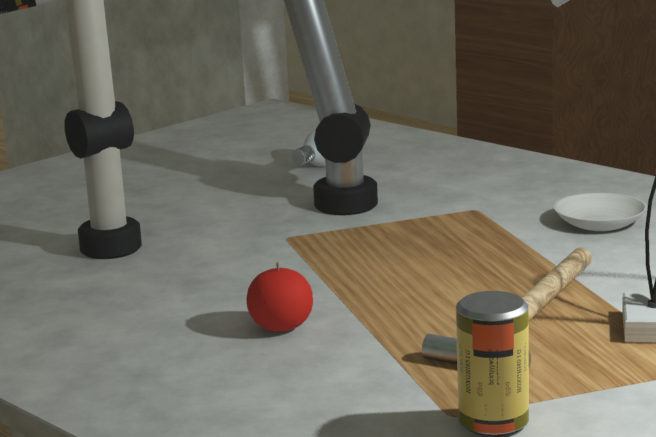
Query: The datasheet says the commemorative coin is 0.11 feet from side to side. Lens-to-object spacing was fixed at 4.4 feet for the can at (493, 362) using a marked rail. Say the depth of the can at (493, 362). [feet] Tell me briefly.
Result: The depth is 4.4 feet.
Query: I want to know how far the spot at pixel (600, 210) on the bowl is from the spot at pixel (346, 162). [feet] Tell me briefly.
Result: I get 1.1 feet.
